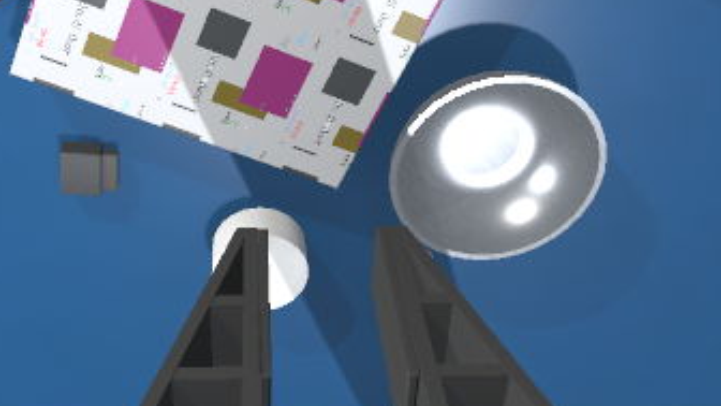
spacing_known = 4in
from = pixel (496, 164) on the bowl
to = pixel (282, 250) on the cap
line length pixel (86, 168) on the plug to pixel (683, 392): 13in.
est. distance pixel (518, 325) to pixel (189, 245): 7in.
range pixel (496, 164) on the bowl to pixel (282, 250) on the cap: 4in.
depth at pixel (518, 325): 17in.
